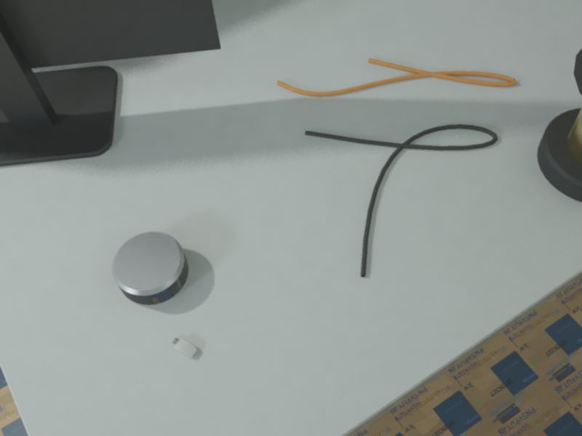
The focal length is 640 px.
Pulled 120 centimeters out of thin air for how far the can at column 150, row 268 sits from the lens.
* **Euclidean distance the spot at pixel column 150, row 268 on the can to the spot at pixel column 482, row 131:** 47 centimeters
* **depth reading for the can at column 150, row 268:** 73.3 centimeters
